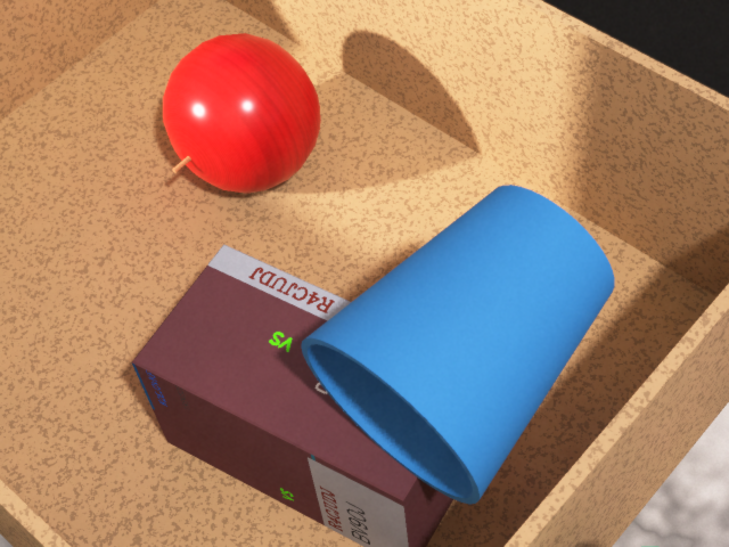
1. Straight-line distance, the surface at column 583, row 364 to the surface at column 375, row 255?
11.5 cm
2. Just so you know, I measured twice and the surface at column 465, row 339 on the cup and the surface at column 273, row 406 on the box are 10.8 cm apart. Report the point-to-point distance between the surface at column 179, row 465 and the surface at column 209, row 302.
8.4 cm
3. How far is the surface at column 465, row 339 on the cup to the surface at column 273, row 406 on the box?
10.8 cm
